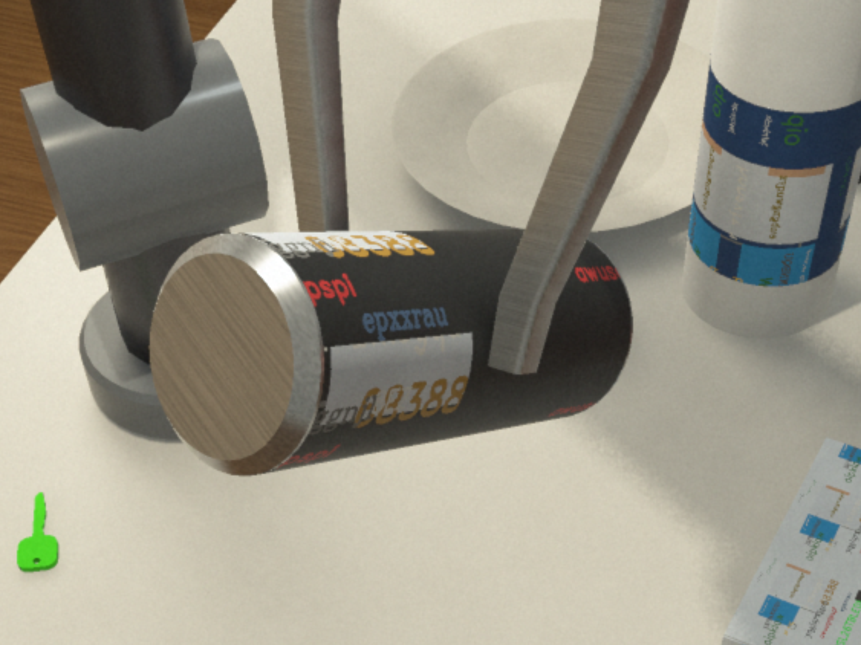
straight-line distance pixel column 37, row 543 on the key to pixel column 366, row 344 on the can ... 51.1 cm
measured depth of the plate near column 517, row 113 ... 101 cm
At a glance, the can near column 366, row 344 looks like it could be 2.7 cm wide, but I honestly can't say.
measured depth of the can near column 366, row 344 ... 32 cm
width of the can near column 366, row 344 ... 5 cm
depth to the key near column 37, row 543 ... 79.6 cm
